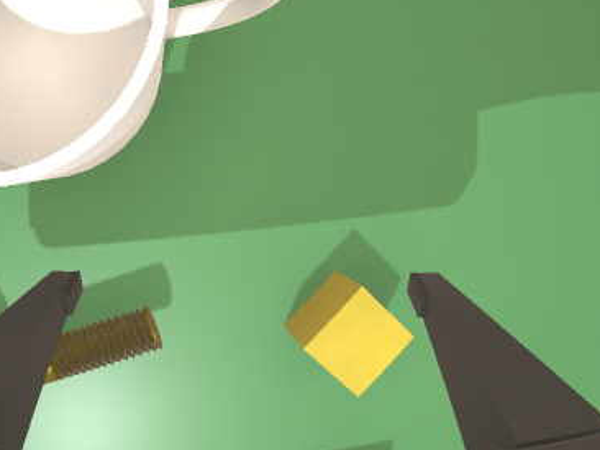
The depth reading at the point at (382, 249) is 8.7 in.
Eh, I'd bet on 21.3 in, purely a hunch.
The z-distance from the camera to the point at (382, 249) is 8.7 in.
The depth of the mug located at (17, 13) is 6.8 in.
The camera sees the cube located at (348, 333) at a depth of 7.5 in.
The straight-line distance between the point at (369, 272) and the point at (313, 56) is 3.4 in.
